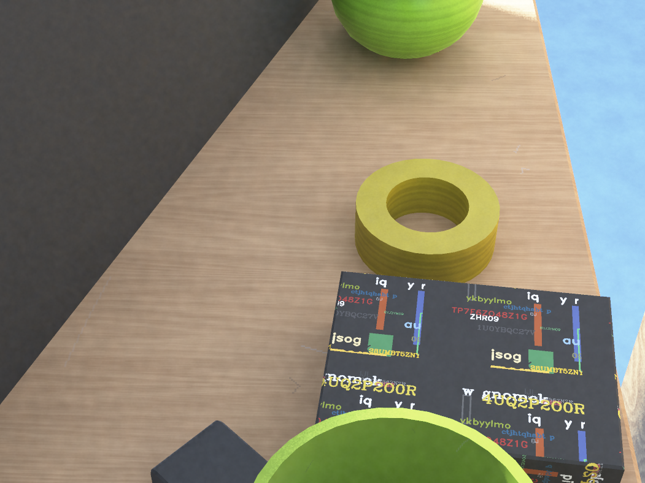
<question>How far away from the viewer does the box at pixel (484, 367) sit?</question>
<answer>It's about 33.8 centimetres away.</answer>
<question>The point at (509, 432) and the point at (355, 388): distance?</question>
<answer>4.9 centimetres or so.</answer>
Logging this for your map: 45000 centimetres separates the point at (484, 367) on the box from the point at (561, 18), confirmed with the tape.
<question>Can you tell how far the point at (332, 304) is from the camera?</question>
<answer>That's 39.6 centimetres.</answer>
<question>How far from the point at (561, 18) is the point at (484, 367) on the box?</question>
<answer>45000 centimetres can't be right. It looks like about 188.5 centimetres.</answer>
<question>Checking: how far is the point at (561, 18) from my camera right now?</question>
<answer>About 210.9 centimetres from the camera.</answer>
